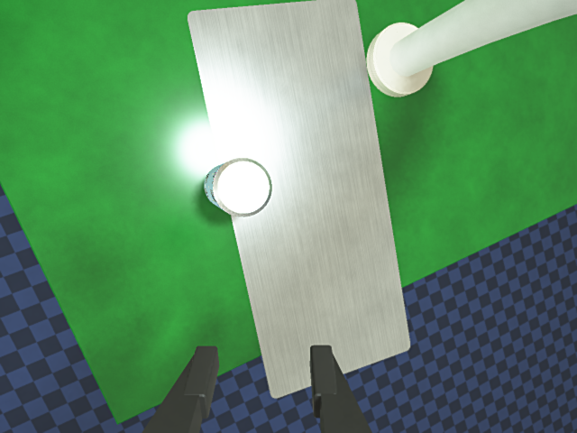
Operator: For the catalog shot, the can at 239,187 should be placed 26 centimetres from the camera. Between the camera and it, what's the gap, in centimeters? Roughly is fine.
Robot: Approx. 33 centimetres.
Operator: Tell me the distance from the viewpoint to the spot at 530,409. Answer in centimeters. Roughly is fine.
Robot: Approx. 153 centimetres.
